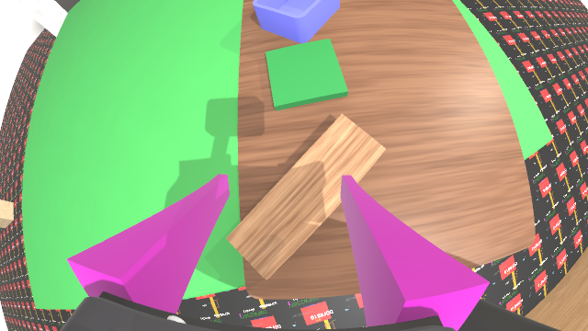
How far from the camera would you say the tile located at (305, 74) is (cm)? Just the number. 24.1
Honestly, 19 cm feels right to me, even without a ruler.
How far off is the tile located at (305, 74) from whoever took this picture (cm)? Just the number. 24.1
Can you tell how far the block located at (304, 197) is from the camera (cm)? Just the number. 19.3
